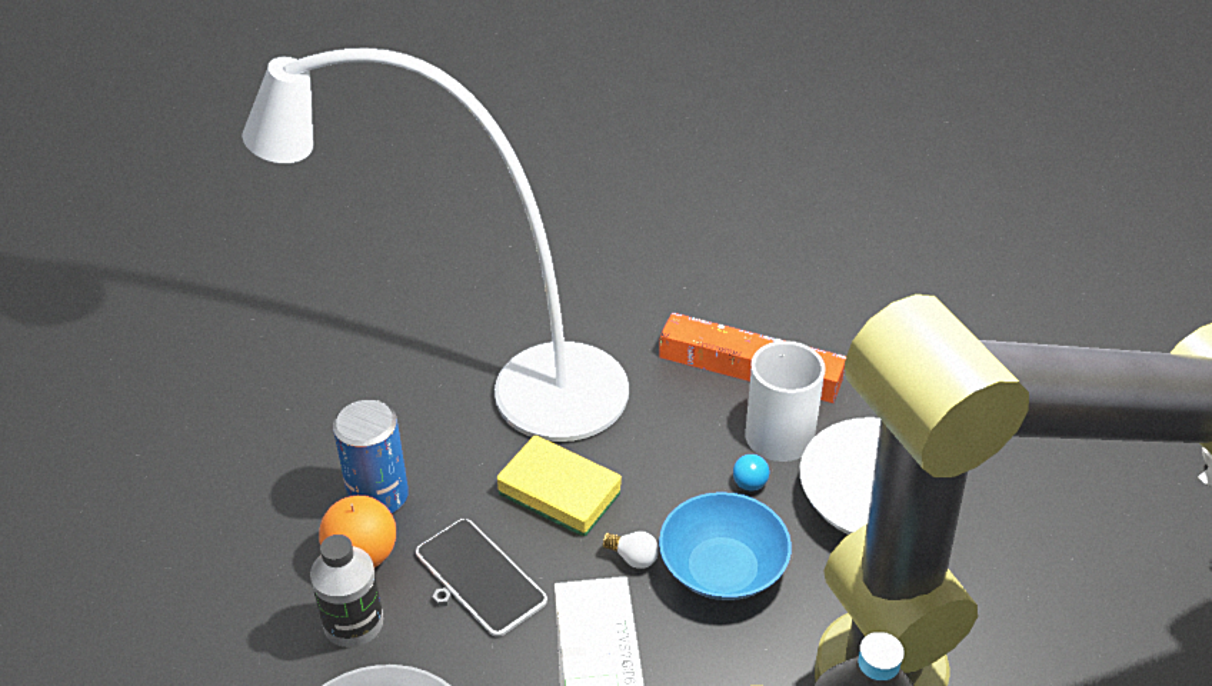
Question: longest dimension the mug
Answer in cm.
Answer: My estimate is 13 cm.

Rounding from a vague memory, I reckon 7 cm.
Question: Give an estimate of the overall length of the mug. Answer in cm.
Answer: I make the mug about 13 cm.

